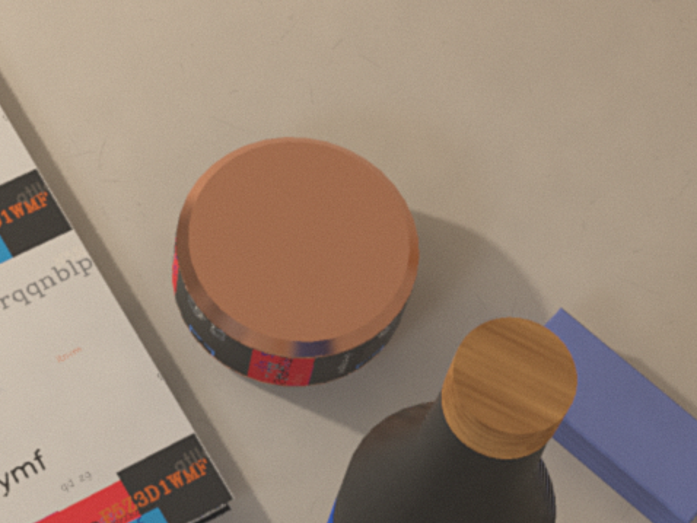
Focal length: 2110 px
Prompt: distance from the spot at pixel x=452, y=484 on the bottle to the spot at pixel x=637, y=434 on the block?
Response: 21 centimetres.

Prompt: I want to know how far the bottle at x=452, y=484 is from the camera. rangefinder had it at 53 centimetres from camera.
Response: 53 centimetres.

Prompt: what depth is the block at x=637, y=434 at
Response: 73 centimetres.

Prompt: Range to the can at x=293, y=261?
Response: 72 centimetres.

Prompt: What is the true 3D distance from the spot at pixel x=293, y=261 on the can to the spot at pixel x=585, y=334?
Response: 11 centimetres.

